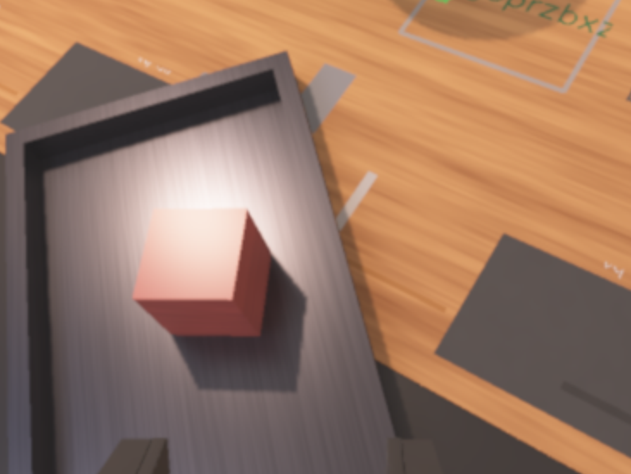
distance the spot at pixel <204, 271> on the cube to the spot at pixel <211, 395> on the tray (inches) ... 1.8
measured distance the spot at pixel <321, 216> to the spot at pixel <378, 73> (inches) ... 3.1
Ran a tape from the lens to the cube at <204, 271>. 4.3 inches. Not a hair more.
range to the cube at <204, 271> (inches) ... 4.3
